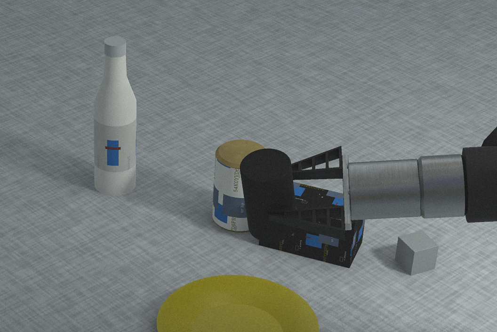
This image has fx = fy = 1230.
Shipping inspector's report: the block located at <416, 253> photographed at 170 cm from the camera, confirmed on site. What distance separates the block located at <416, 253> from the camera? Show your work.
Depth = 170.0 cm (given)
Answer: 170.0 cm
